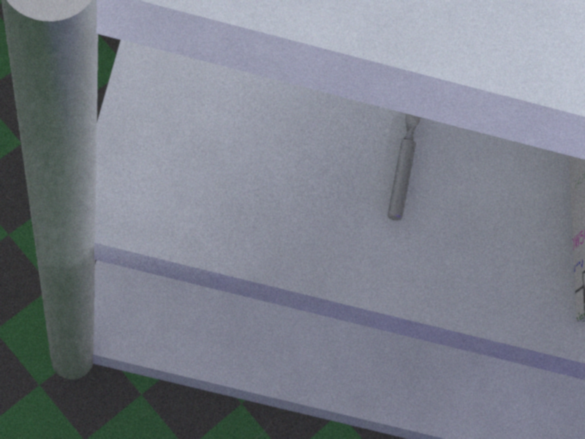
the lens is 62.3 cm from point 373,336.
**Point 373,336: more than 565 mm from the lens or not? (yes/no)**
yes

